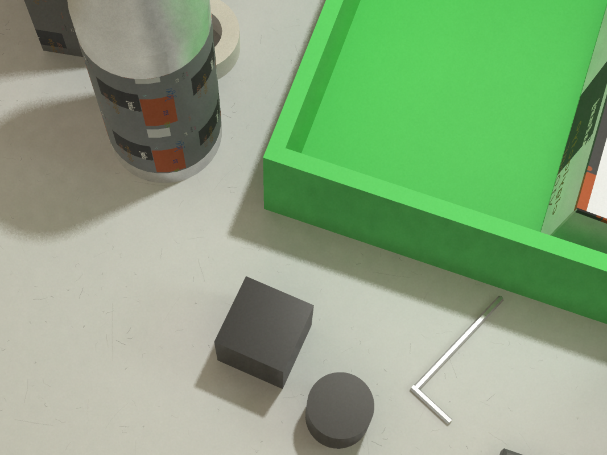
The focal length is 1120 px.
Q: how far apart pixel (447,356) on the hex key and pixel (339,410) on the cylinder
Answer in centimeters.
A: 7.9cm
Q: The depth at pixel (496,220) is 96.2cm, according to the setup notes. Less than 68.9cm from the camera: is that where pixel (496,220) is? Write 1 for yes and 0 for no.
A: 0
